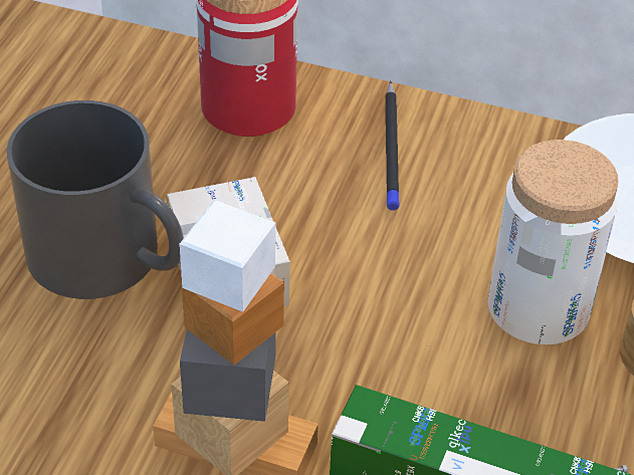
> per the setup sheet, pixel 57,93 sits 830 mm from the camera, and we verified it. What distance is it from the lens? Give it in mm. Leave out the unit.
830
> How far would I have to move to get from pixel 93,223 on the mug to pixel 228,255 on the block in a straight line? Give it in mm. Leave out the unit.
158
